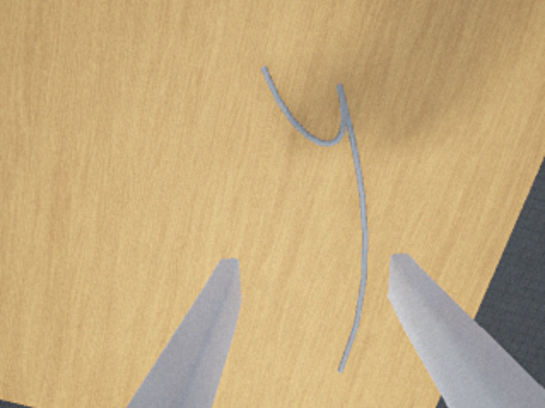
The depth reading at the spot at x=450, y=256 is 35 cm.
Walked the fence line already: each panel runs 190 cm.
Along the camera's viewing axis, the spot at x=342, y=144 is 33 cm out.
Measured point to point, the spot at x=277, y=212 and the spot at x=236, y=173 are 6 cm apart.
